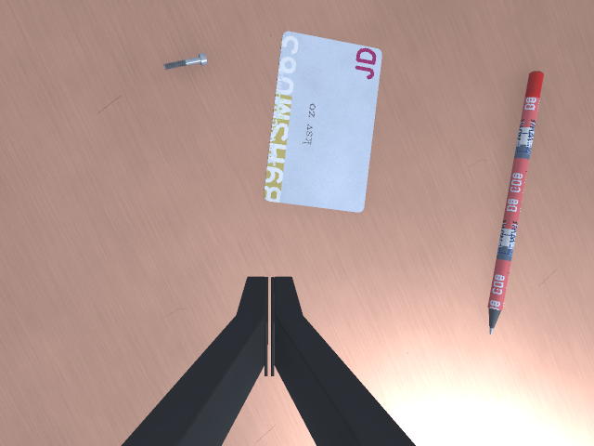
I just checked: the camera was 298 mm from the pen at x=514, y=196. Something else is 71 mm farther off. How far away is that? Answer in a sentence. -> It works out to 369 mm.
